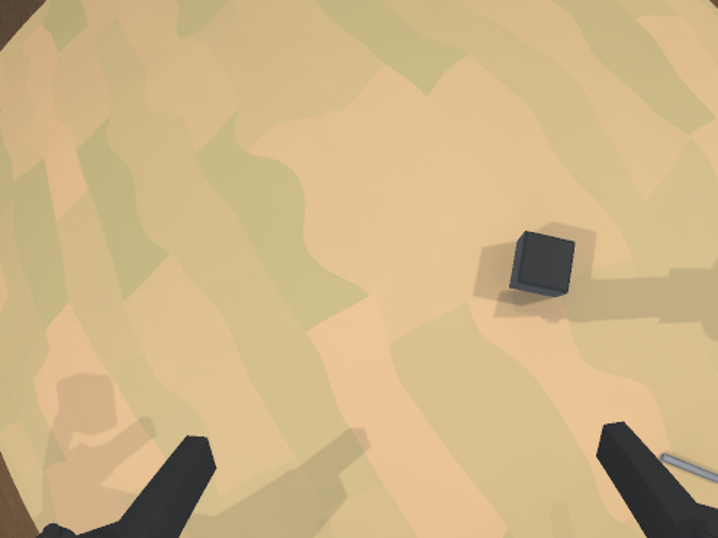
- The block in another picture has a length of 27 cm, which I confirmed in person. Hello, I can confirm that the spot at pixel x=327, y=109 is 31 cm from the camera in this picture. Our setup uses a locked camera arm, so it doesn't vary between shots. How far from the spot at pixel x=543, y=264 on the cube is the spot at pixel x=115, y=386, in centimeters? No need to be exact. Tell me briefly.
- It comes to 34 cm.
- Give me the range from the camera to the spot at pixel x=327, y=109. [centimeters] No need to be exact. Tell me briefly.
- 31 cm, going by the figure you gave.
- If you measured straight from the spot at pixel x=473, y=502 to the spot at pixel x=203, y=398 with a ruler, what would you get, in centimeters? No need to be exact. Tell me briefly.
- Straight line: 21 cm.
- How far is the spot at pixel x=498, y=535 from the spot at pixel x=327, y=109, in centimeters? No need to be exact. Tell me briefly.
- It comes to 34 cm.
